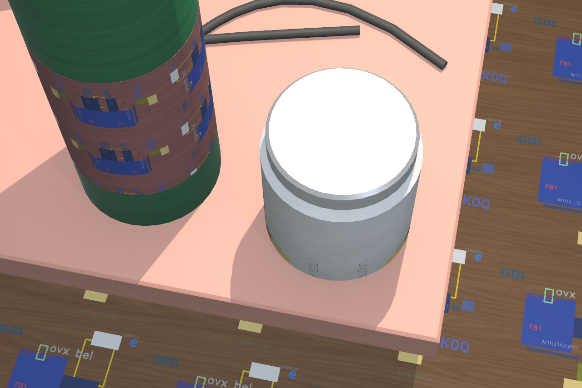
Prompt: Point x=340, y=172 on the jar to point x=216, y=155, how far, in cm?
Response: 12 centimetres

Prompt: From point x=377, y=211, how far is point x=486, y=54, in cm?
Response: 103 centimetres

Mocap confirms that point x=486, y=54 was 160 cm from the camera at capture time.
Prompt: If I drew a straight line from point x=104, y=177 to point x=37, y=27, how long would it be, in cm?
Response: 14 centimetres

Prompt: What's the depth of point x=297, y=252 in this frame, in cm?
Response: 62.7 centimetres

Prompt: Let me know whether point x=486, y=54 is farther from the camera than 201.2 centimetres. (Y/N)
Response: N

